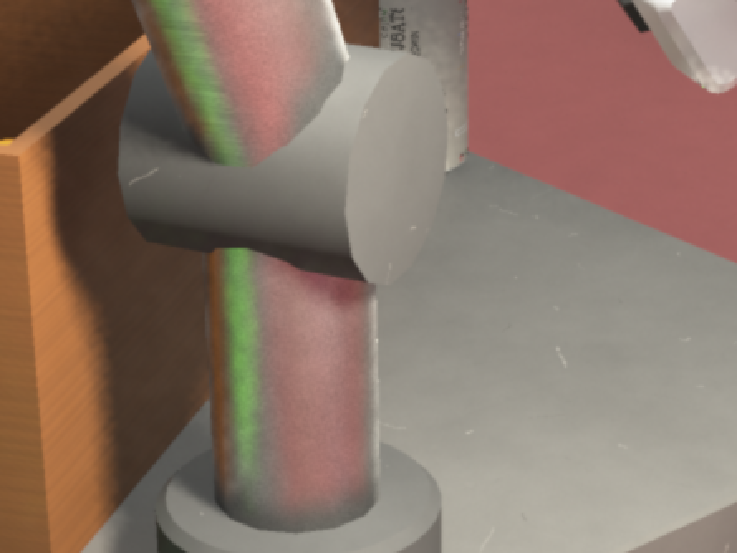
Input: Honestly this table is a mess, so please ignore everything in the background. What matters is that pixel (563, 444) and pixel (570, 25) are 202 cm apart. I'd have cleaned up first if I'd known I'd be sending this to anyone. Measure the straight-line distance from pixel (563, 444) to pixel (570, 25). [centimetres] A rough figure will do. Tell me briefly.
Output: 202 cm
